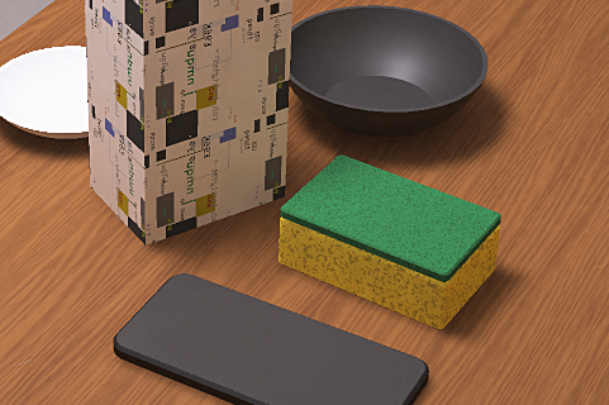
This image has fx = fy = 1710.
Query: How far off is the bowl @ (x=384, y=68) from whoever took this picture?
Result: Depth: 1101 mm.
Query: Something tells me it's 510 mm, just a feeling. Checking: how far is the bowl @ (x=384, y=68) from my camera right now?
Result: Around 1101 mm.
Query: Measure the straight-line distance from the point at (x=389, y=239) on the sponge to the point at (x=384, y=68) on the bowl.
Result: ~227 mm
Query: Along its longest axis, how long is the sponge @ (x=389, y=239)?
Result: Approximately 111 mm.
